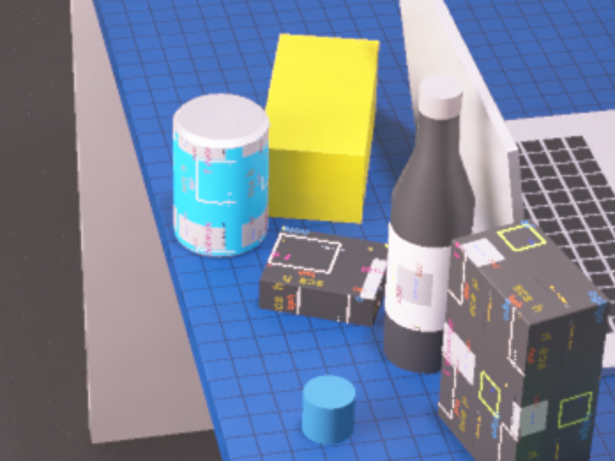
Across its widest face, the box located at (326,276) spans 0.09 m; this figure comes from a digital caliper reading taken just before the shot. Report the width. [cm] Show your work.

True span ~ 9.0 cm (given)
So the width is 9.0 cm.
